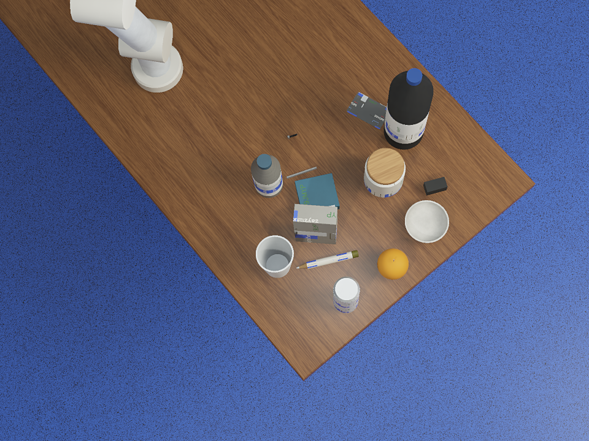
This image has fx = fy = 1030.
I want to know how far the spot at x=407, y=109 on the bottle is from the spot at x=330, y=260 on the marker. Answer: 0.37 m
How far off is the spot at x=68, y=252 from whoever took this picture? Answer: 3.02 m
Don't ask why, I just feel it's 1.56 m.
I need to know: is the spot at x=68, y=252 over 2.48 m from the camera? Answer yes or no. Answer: yes
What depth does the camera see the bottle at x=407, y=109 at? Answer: 2.04 m
